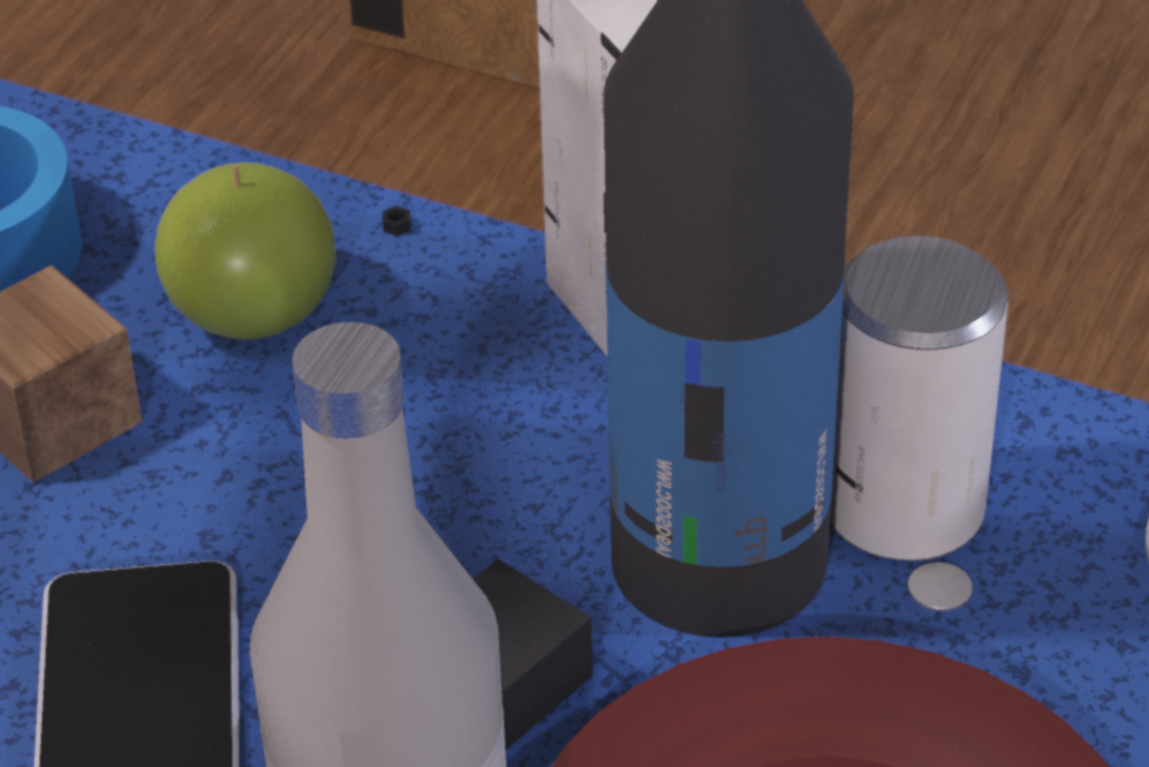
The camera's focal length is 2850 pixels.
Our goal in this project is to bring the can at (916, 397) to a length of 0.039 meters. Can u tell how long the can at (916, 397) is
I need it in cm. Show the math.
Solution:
Distance from the camera ≈ 112.6 cm
Endpoints: (910, 559), (928, 237)
Size in the image = √((928 - 910)² + (559 - 237)²) = 323 px
Physical size = distance from the camera × size in the image / focal length = 112.6 × 323 / 2850 = 12.8 cm
